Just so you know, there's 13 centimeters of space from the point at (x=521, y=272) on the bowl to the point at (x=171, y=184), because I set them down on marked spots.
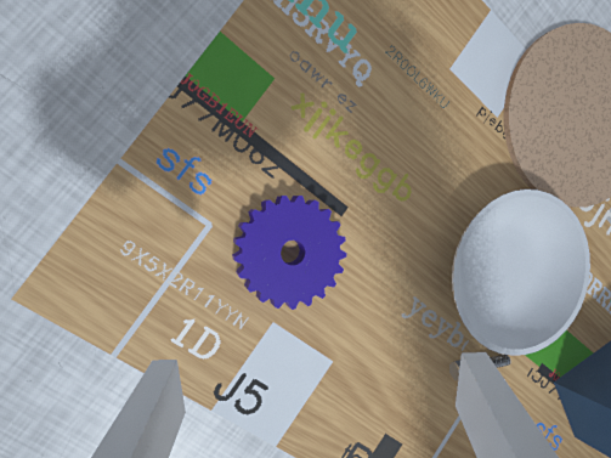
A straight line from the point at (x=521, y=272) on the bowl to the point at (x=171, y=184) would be 13 centimeters long.
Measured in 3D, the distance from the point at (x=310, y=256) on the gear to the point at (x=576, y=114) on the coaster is 12 centimeters.
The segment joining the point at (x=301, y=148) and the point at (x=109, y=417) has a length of 10 centimeters.
